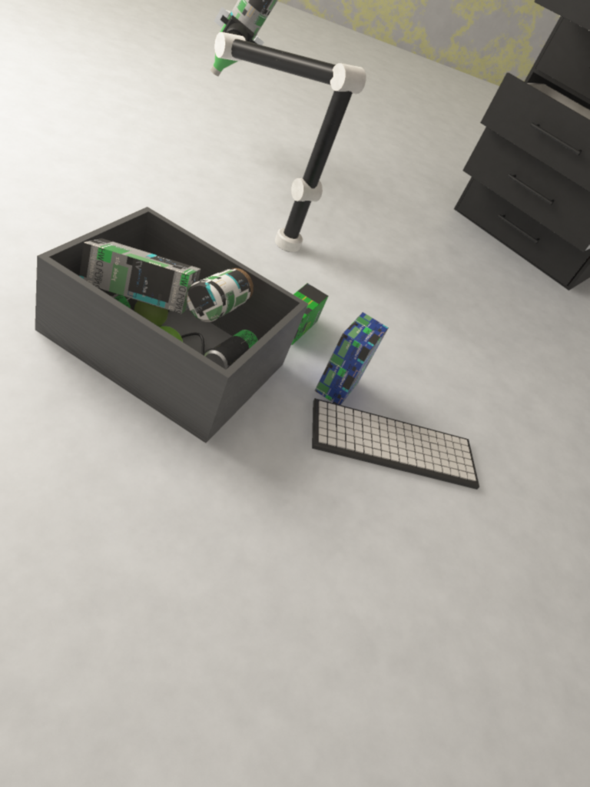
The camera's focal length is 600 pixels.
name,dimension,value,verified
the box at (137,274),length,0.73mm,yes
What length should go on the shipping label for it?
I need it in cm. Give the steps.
0.73mm can't be right, so I'll go by the picture.
Distance from the camera ≈ 107.5 cm
Edges: (82, 257), (187, 290)
Size in the image = sqrt((187 - 82)^2 + (290 - 257)^2) = 110 px
Physical size = distance from the camera * size in the image / focal length = 107.5 * 110 / 600 = 19.7 cm
